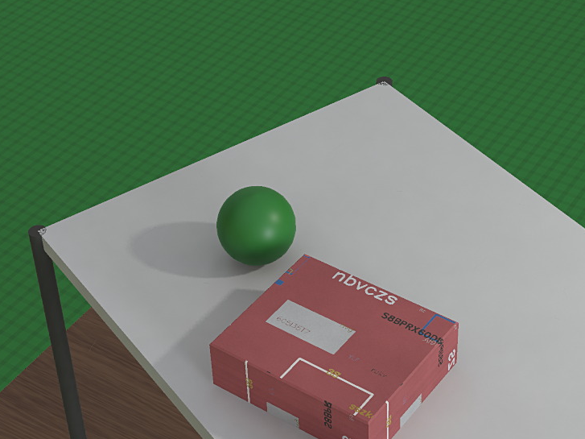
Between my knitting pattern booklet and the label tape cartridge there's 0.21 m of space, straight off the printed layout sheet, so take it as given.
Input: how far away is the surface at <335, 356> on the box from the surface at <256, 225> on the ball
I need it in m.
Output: 0.091
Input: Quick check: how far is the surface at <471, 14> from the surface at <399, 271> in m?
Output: 2.561
